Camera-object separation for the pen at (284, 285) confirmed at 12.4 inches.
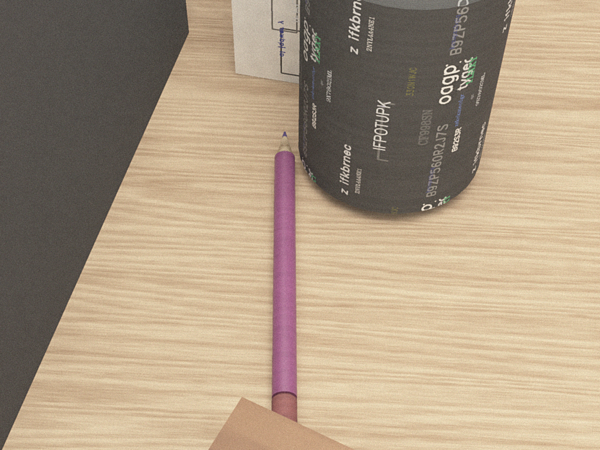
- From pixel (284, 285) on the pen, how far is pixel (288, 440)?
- It comes to 3.3 inches.
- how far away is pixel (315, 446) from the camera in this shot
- It's 9.3 inches away.
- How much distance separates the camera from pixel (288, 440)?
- That's 9.4 inches.
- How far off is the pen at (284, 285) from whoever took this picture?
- You said it's 12.4 inches.
